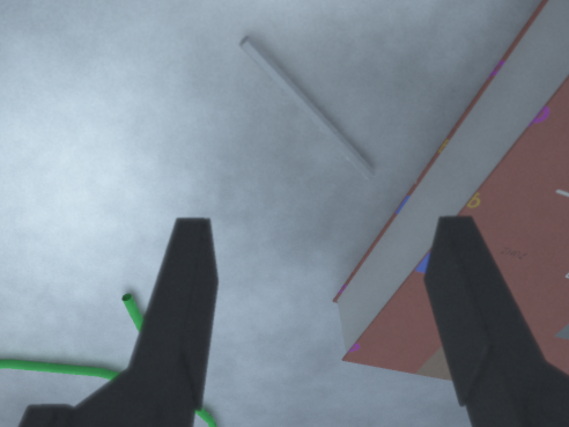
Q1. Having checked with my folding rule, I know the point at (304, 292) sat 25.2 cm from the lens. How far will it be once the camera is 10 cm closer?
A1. 15.2 cm

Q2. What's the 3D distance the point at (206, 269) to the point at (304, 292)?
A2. 14 cm

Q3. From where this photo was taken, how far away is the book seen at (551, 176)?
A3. 16.5 cm

